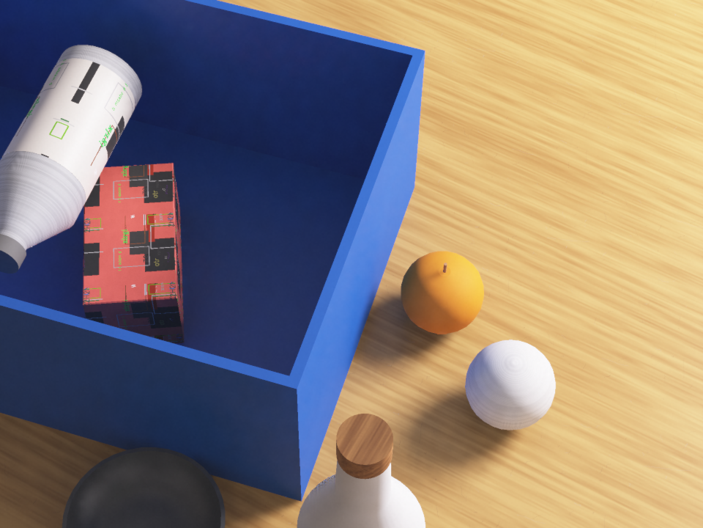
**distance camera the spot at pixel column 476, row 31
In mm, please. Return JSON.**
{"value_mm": 1340}

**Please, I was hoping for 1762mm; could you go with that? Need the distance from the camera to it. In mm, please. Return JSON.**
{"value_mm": 1340}

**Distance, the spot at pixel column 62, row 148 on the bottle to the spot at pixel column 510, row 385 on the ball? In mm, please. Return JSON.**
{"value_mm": 371}

